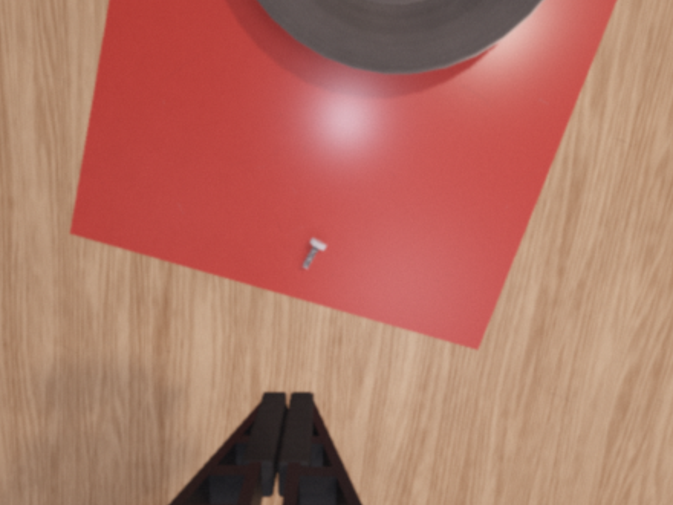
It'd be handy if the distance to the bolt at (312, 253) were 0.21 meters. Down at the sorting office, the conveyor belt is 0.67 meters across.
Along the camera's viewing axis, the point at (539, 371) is 0.306 meters out.
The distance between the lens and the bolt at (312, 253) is 0.276 meters.
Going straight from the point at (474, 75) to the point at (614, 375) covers 0.259 meters.
